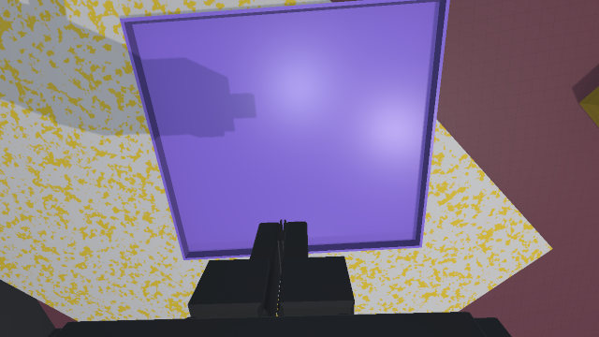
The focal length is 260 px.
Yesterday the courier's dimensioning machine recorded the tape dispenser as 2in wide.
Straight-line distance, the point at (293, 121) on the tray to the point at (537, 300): 12.9in.
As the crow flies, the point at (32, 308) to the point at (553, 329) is 30.6in.
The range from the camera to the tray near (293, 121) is 8.4in.
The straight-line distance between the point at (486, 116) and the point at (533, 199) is 3.9in.
